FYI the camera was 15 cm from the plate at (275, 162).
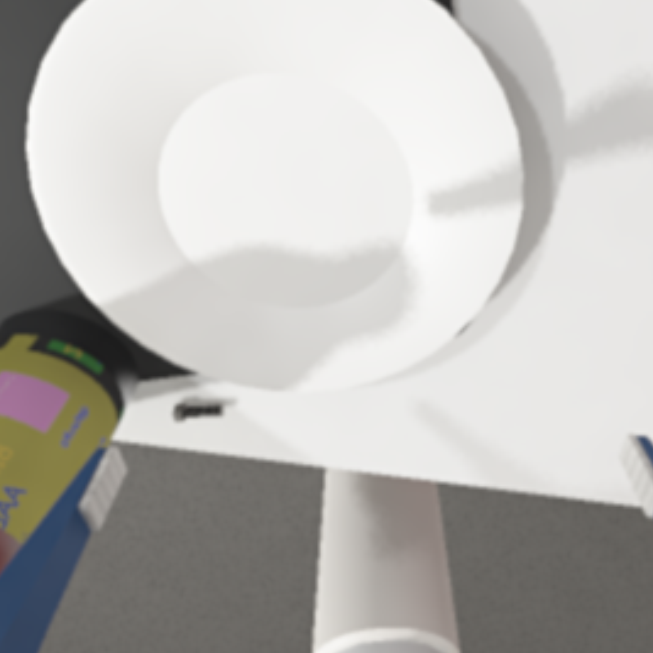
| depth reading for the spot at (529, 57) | 13 cm |
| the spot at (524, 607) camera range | 154 cm |
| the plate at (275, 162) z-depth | 15 cm |
